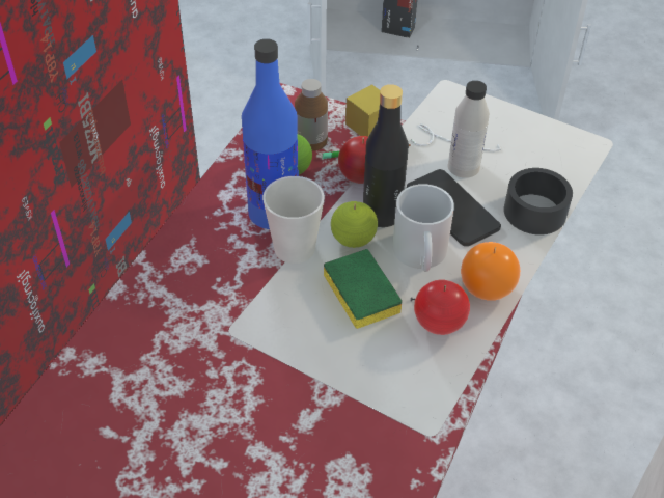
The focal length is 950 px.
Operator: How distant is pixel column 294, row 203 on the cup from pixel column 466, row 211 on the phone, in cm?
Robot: Looks like 26.5 centimeters.
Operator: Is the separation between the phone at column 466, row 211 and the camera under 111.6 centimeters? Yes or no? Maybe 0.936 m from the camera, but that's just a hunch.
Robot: no
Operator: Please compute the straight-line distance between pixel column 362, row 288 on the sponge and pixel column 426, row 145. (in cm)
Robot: That's roughly 34.5 centimeters.
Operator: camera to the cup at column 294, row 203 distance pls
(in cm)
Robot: Estimated at 136.2 centimeters.
